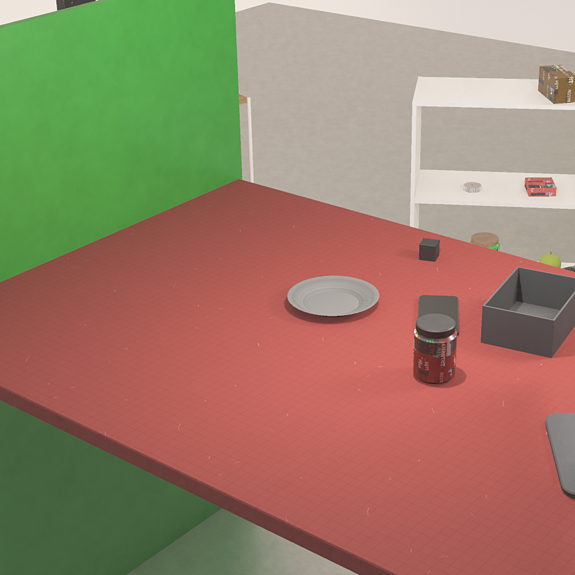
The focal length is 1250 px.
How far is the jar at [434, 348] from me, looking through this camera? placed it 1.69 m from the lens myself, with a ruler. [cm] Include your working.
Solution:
Depth ≈ 169.0 cm (given)
There's nothing to calculate: the depth is 169.0 cm.
